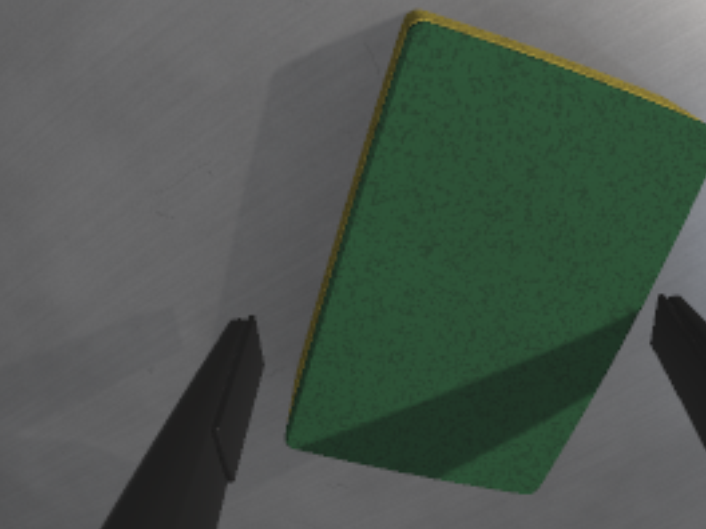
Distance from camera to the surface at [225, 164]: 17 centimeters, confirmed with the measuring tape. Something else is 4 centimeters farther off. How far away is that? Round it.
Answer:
That comes to 21 centimeters.
